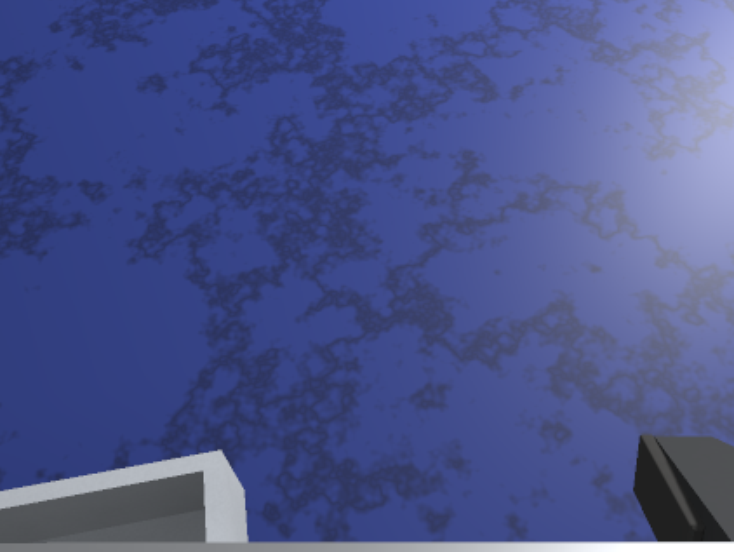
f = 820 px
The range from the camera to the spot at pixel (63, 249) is 26.6 cm.
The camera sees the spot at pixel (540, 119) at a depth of 28.1 cm.
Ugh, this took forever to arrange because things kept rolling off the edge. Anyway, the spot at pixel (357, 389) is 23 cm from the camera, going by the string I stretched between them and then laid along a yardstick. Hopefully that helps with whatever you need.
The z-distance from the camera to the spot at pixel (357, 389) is 23 cm.
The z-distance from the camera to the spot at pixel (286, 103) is 29.9 cm.
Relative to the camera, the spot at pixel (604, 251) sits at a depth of 24.9 cm.
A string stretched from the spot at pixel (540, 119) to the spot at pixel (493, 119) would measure 1.6 cm.
